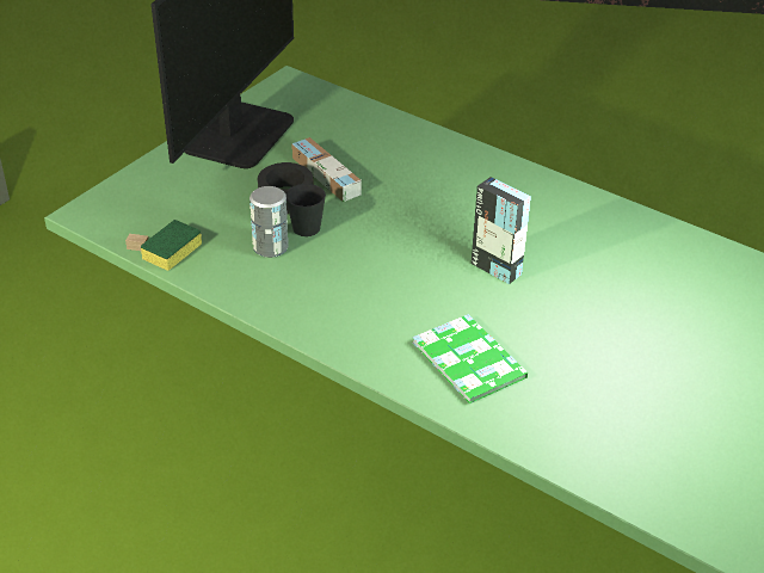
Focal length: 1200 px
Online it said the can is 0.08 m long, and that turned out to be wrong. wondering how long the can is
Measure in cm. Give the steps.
Depth: about 221.1 cm
Opposite edges: (267, 186), (271, 256)
Size in the image = sqrt((271 - 267)^2 + (256 - 186)^2) = 70 px
Physical size = depth * size in the image / focal length = 221.1 * 70 / 1200 = 12.9 cm
